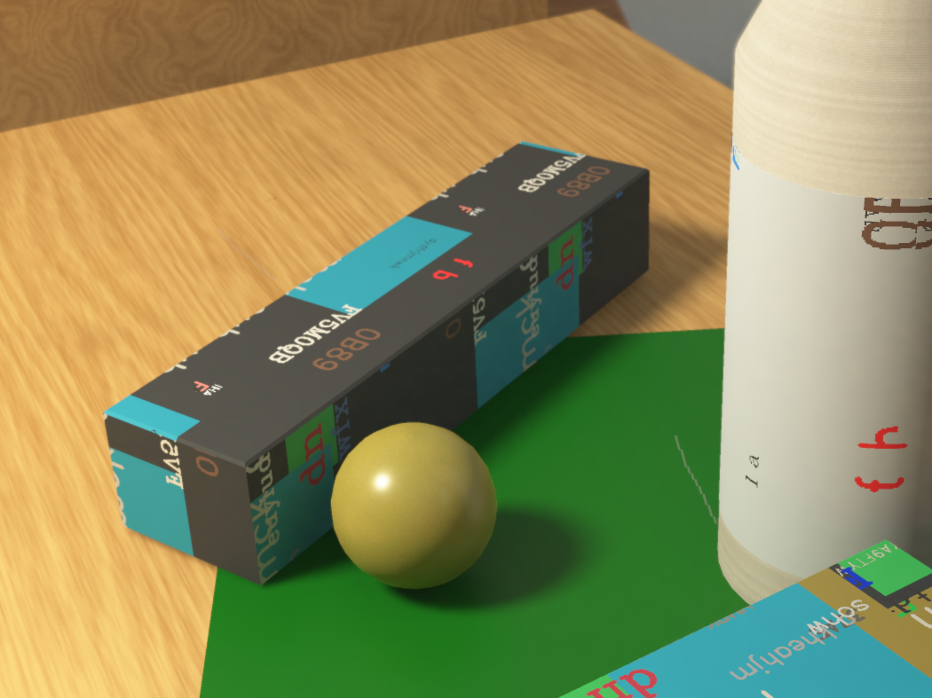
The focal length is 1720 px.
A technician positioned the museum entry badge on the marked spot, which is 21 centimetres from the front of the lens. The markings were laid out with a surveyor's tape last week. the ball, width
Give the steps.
Depth ≈ 40.4 cm
Edges: (331, 505), (495, 505)
Size in the image = 495 - 331 = 164 px
True size = depth · size in the image / focal length = 40.4 · 164 / 1720 = 3.9 cm
